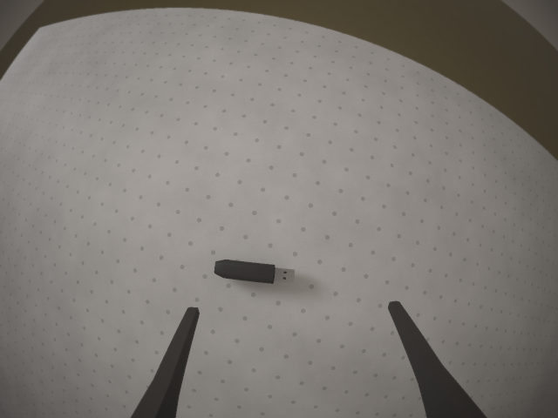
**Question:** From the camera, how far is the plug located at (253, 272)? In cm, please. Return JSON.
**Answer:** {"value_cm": 14.4}

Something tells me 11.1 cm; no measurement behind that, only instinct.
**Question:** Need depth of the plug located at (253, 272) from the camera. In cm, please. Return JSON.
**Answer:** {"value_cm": 14.4}

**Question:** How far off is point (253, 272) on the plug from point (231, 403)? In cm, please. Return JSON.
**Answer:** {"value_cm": 10}

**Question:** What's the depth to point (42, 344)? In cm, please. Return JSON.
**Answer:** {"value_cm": 13.3}

